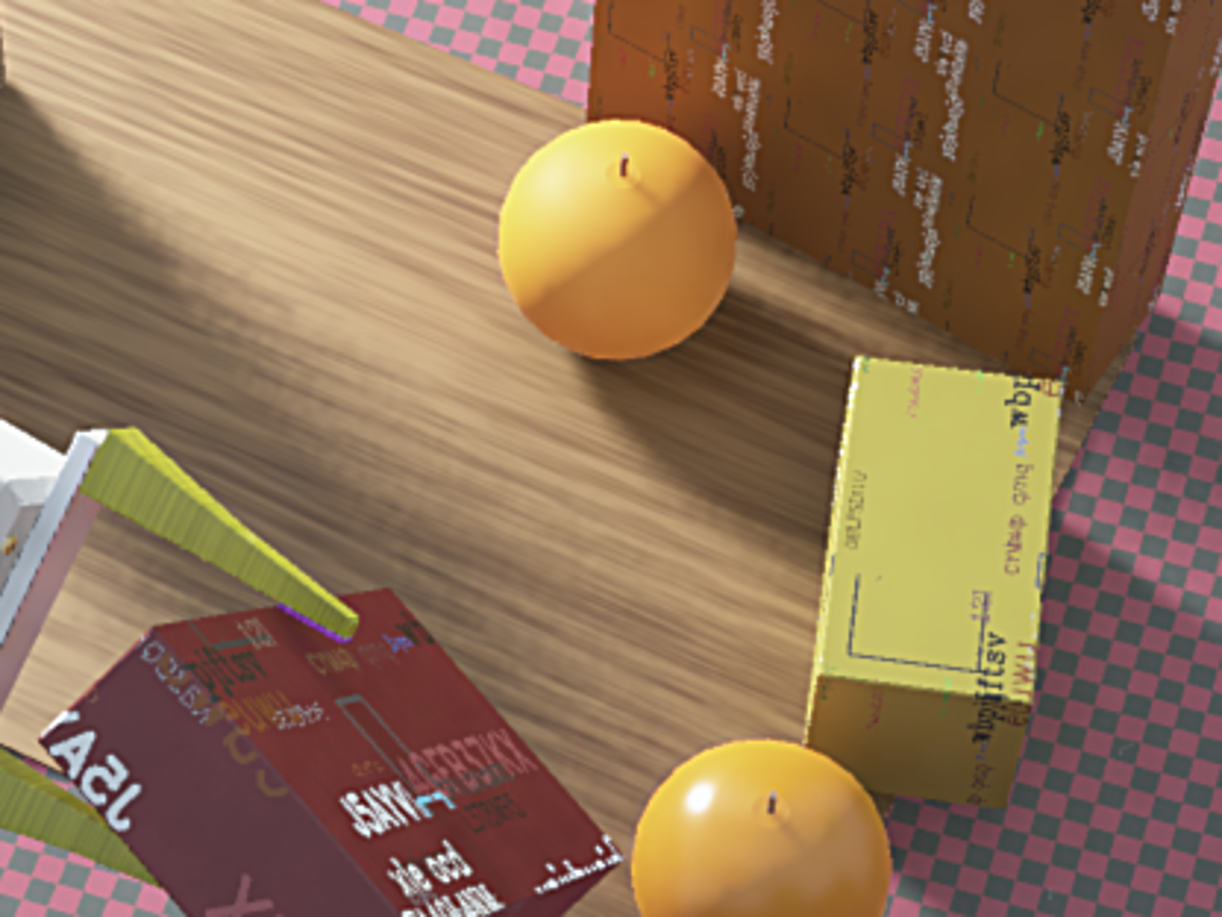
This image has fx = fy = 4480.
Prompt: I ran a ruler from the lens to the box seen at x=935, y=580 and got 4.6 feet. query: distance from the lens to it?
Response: No need to estimate: it's 4.6 feet.

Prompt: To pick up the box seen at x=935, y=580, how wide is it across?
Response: 0.2 feet wide.

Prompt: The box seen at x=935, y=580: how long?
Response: It's 0.4 feet long.

